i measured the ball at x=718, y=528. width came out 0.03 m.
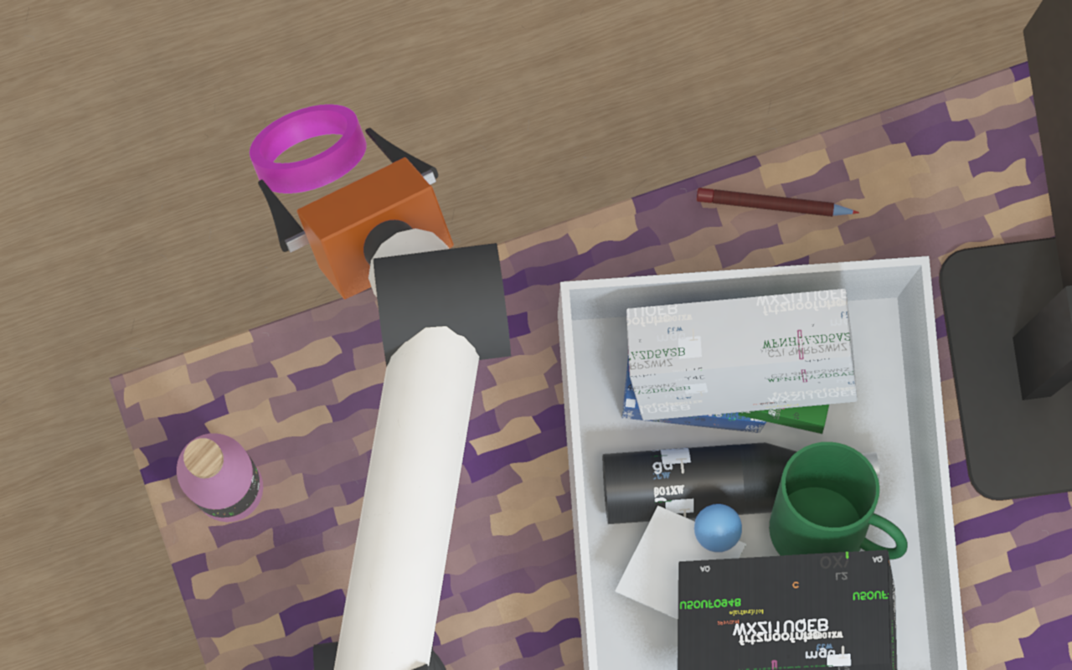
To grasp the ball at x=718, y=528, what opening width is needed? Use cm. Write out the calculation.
Physical size ≈ 3.0 cm (from the question)
Answer: 3.0 cm
